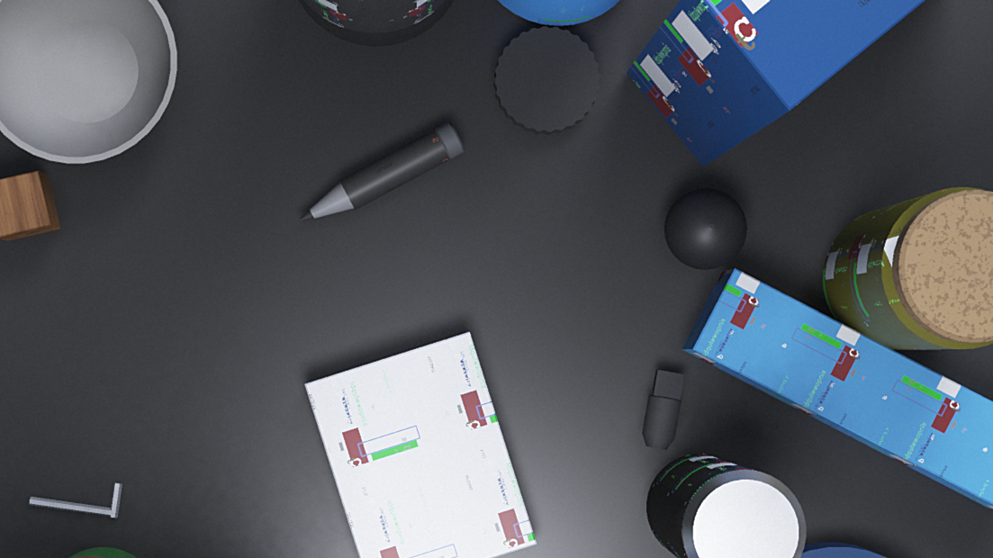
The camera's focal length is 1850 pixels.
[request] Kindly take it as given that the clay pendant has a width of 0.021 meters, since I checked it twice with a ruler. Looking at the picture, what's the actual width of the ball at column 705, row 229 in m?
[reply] about 0.039 meters
